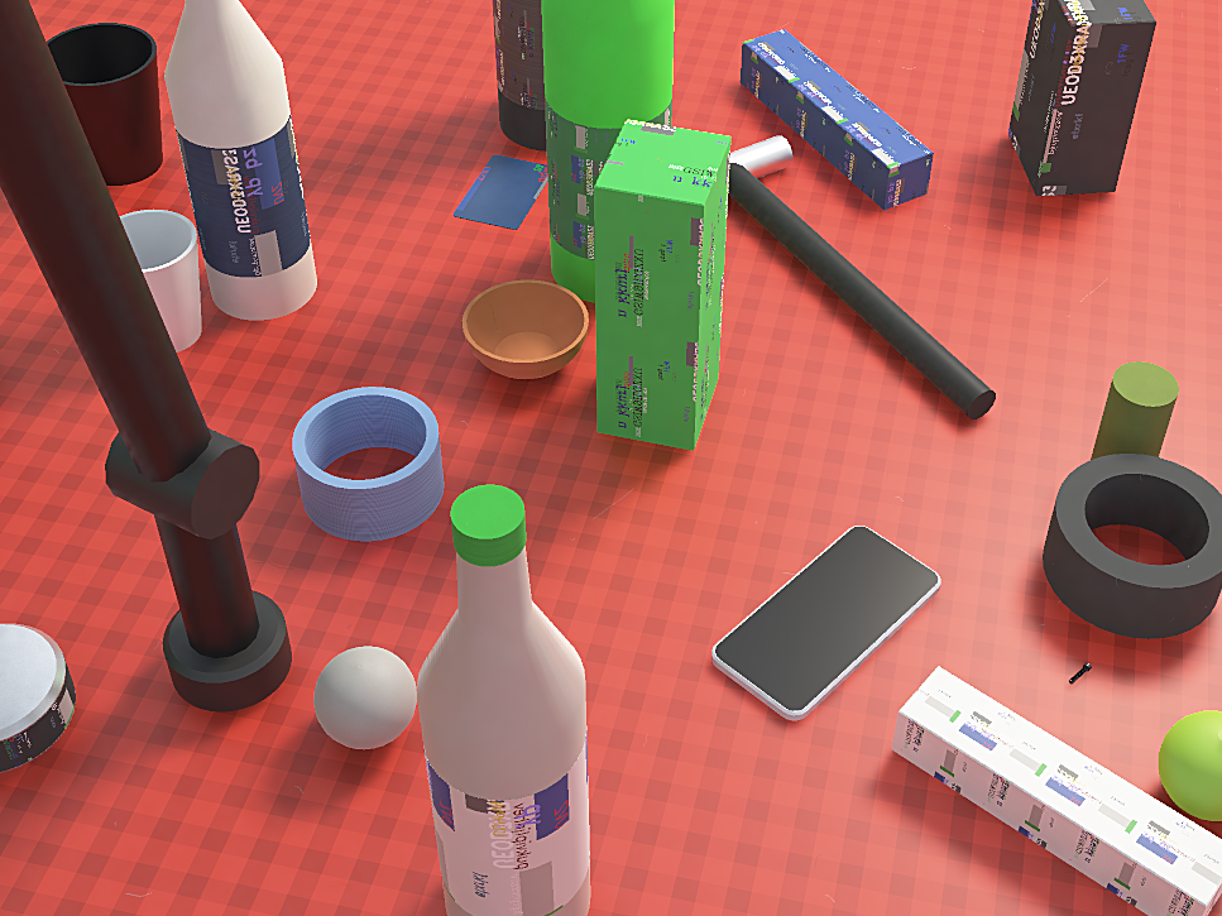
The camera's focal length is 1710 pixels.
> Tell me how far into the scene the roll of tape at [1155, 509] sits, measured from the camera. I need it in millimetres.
The roll of tape at [1155, 509] has a depth from the camera of 1095 millimeters.
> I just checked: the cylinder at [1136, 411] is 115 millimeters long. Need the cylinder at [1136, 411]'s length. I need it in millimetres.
Along its longest axis, the cylinder at [1136, 411] measures 115 millimeters.
